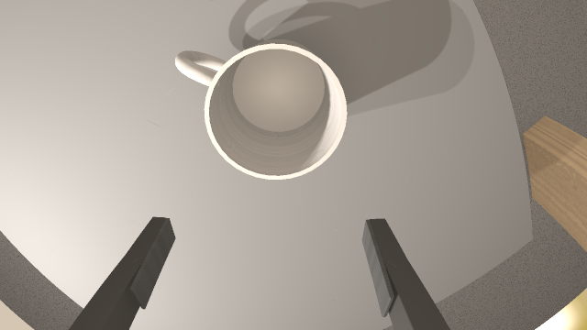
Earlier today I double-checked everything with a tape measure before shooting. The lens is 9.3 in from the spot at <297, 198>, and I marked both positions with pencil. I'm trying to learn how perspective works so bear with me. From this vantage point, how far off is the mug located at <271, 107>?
7.8 in from the camera.
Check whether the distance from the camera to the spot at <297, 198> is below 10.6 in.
Yes
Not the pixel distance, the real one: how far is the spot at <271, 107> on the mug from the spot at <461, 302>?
Straight line: 73.5 in.
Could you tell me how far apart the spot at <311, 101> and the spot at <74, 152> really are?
8.6 in
